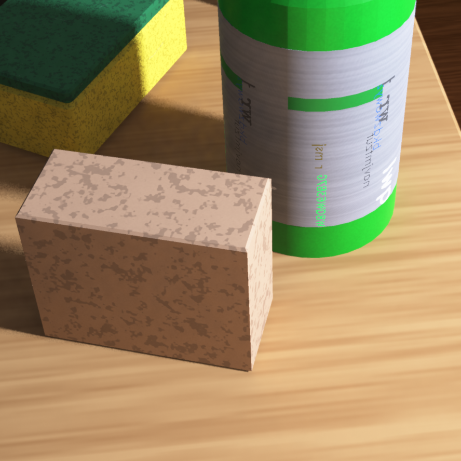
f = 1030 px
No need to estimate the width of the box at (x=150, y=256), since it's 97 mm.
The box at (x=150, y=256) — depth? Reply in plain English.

Depth: 361 mm.

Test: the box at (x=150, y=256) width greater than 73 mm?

Yes

